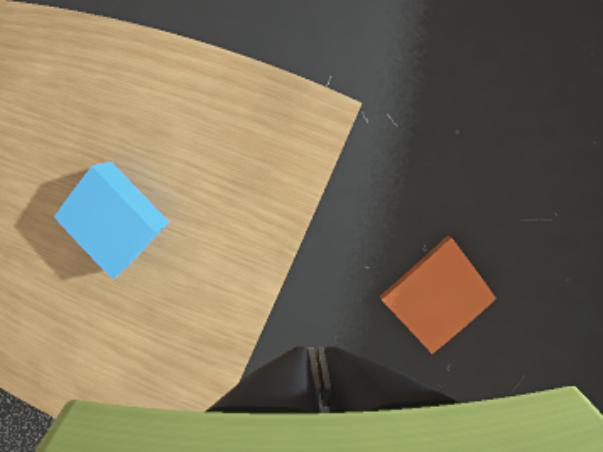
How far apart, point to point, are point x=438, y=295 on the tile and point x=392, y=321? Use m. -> 0.04 m
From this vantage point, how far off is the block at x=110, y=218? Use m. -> 0.21 m
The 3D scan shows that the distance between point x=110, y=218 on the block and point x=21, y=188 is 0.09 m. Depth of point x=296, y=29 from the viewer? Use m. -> 0.2 m
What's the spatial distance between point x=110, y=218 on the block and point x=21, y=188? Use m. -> 0.09 m
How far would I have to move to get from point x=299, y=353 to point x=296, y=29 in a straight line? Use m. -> 0.18 m
